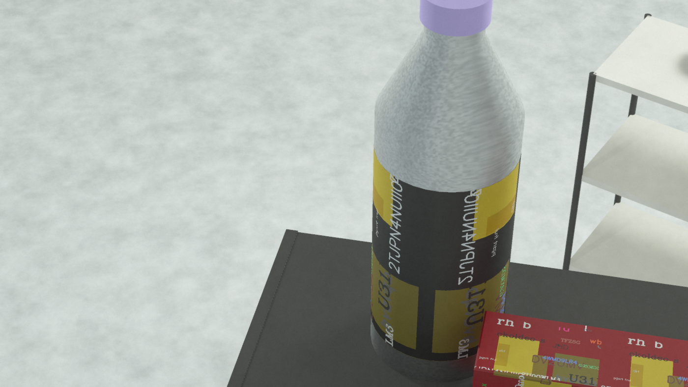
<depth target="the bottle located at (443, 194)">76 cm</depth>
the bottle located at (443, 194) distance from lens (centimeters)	76
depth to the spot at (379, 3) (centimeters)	452
